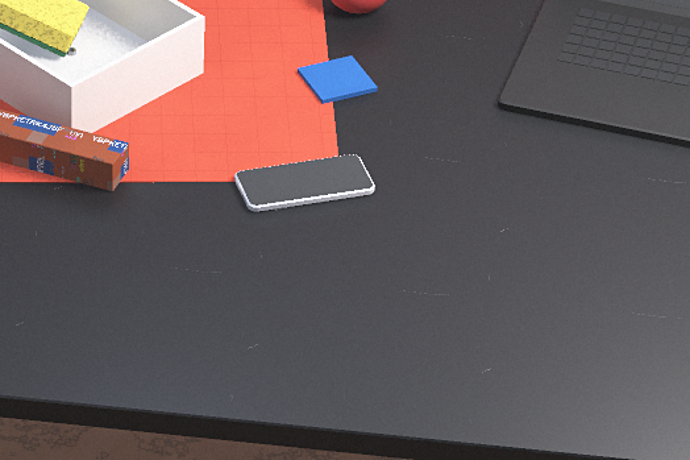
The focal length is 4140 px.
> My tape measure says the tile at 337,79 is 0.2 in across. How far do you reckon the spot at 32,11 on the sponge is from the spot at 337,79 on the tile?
~1.1 ft
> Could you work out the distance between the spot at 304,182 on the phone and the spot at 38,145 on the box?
~0.9 ft
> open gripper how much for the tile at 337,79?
Roughly 0.2 ft. The 0.2 in figure must have the wrong number or unit.
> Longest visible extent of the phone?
~0.5 ft
